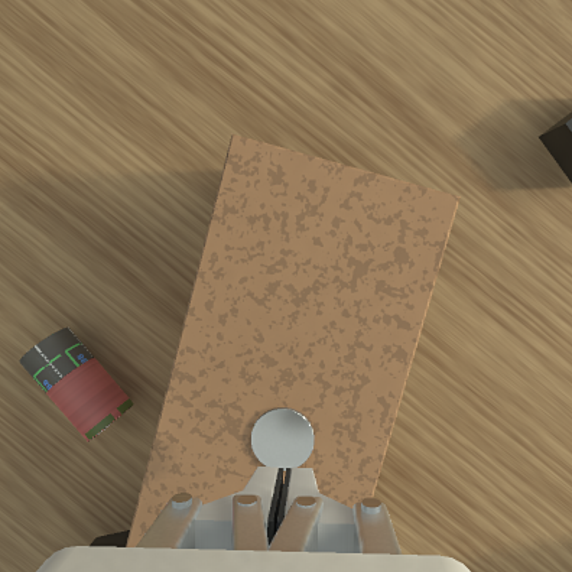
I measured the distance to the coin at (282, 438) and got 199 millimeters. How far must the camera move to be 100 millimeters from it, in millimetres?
99 millimeters
